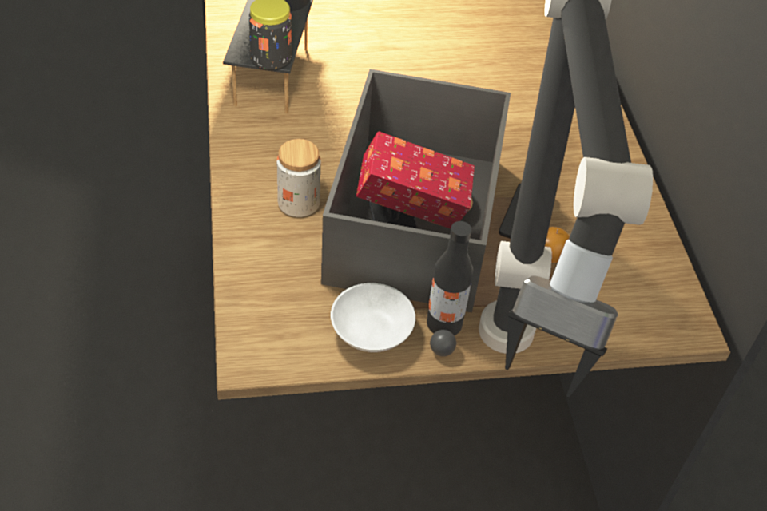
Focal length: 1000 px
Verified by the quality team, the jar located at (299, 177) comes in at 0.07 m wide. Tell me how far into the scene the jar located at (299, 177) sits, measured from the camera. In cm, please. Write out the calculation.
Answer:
Real size ~ 7.0 cm (as stated)
Endpoints: (277, 178), (319, 178)
Size in pixels = 319 - 277 = 42 px
Distance = focal length * real size / size in pixels = 1000 * 7.0 / 42 = 166.7 cm
